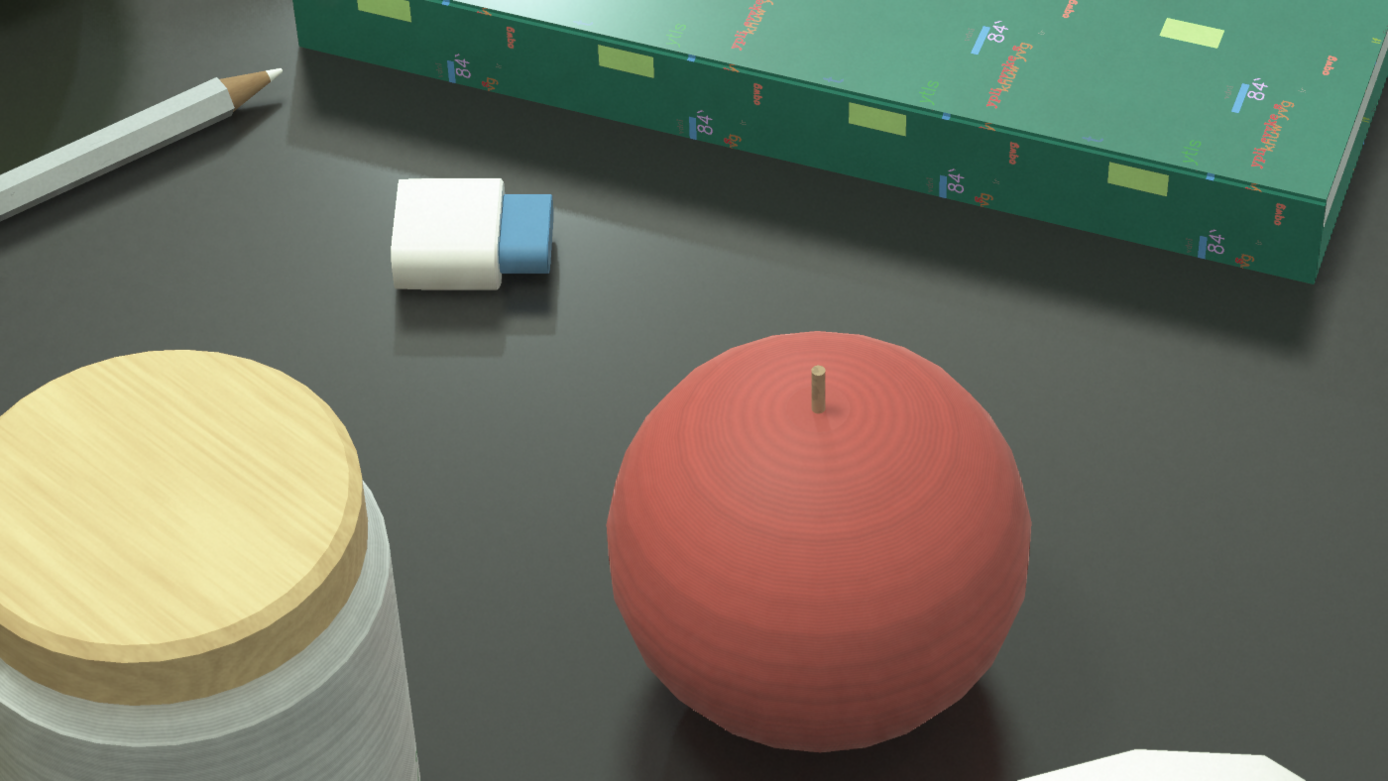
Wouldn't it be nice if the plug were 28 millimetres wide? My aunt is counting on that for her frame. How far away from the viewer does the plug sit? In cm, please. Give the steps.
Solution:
Actual span ≈ 3.4 cm
Opposite edges: (393, 233), (551, 233)
Apparent span = 551 - 393 = 158 px
Focal length ≈ 3690 px
Depth = focal length · actual span / apparent span = 3690 · 3.4 / 158 = 79.4 cm
